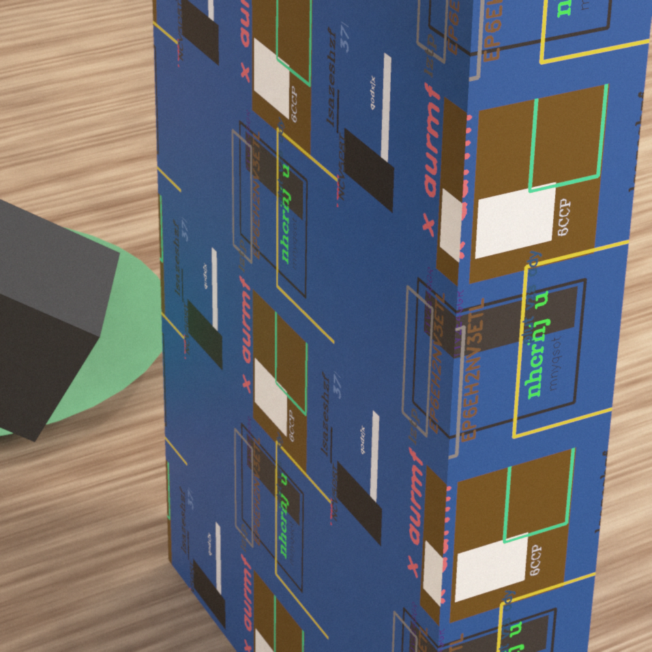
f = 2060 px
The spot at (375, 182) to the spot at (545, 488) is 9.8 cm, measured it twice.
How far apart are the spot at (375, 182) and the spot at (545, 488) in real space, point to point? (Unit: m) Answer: 0.098 m.
